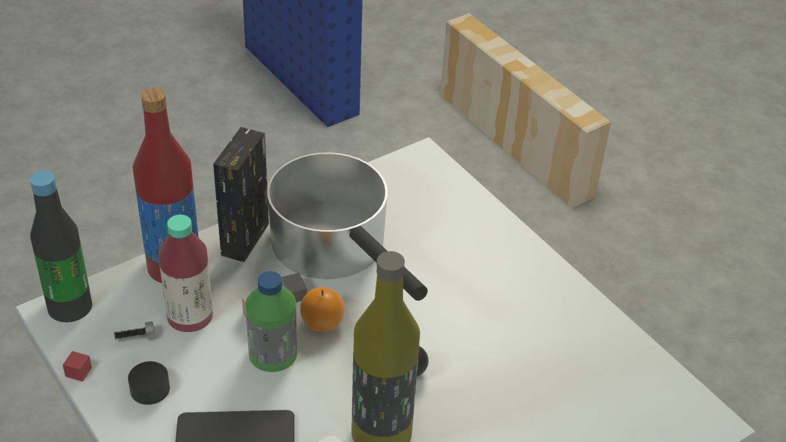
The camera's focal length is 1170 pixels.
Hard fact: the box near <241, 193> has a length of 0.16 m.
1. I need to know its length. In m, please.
0.16 m
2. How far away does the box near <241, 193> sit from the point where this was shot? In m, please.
1.33 m
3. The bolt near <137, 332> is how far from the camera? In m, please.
1.3 m
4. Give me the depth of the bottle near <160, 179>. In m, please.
1.26 m
